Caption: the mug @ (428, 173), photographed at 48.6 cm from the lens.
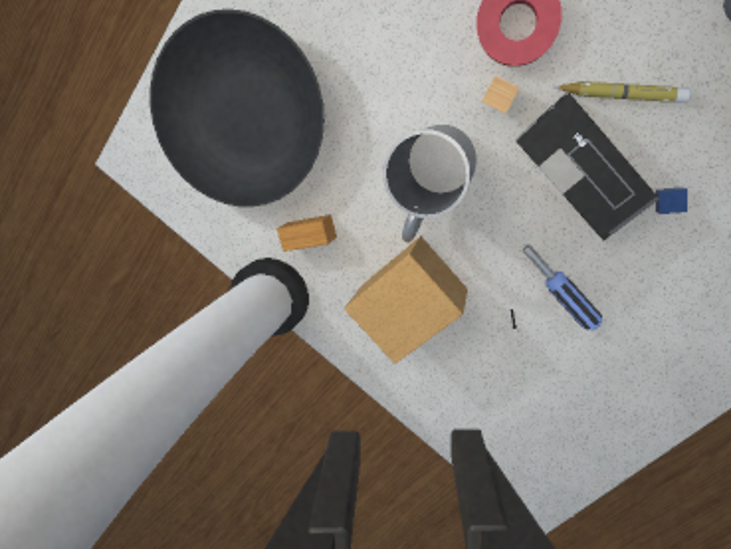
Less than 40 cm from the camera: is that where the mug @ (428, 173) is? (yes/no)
No

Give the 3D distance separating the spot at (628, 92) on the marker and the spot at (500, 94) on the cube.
~11.1 cm

